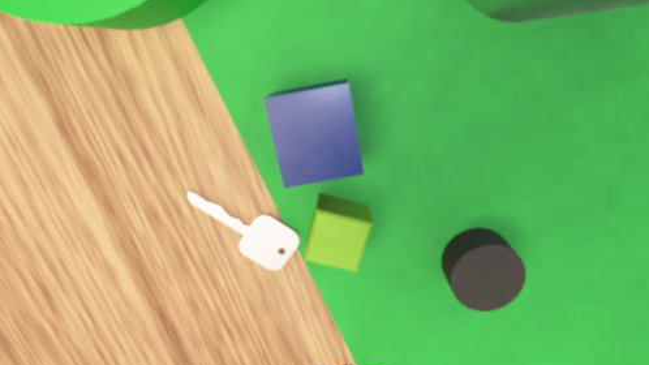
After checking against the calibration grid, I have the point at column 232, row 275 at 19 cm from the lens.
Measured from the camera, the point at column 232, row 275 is 19 cm away.
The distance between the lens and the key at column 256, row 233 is 18 cm.
